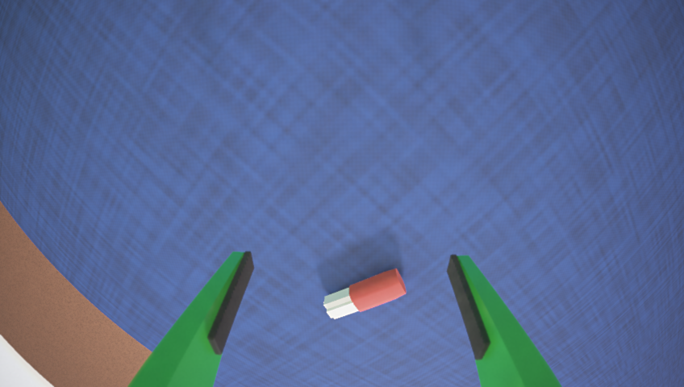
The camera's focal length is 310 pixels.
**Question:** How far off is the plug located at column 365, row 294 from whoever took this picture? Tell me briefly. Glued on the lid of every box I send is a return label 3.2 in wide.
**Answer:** Around 5.8 in.

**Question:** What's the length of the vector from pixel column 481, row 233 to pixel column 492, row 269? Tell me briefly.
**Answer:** They're about 1 in apart.

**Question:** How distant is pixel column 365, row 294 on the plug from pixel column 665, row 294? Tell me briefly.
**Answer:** approx 11.5 in

